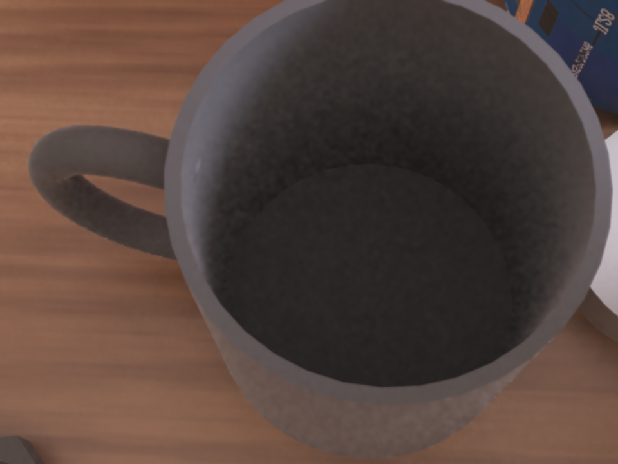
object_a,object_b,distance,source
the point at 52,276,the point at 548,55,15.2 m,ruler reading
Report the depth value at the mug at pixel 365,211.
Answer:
30.8 cm
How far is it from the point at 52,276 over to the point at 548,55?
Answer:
It looks closer to 15.2 cm, so I'd double-check that 15.2 m.
